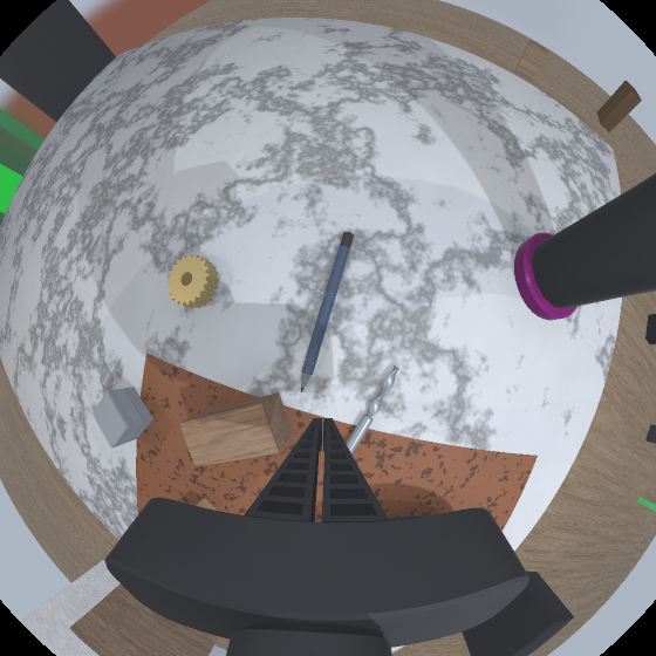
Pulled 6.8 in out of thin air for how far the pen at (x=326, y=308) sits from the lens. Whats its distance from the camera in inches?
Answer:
8.5 in
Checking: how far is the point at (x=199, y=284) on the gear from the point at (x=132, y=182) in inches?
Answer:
9.4 in
